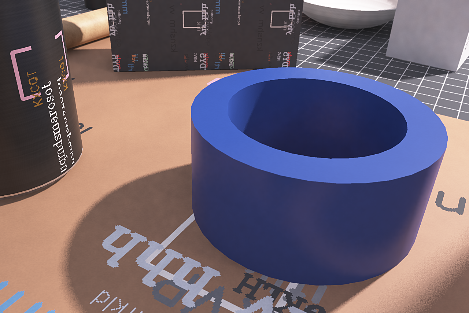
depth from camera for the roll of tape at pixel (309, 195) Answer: about 15 cm
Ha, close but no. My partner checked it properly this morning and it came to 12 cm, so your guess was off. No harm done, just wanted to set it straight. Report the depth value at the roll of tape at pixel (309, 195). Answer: 12 cm
